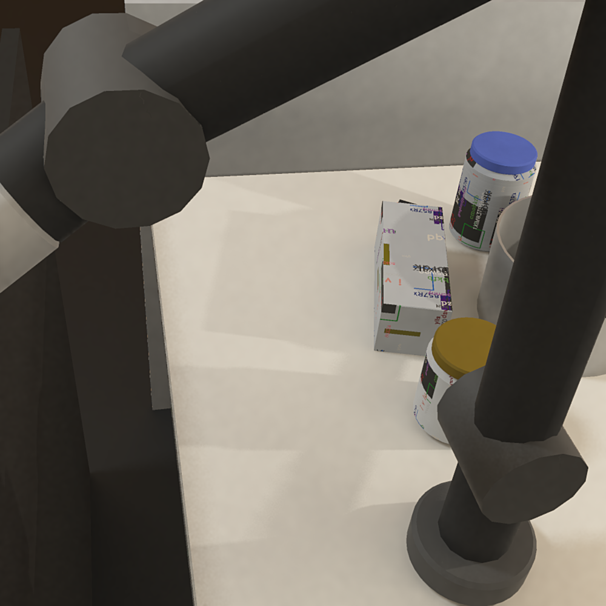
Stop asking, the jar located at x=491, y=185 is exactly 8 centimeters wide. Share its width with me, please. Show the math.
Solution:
True span = 8.0 cm (your figure)
So the width is 8.0 cm.
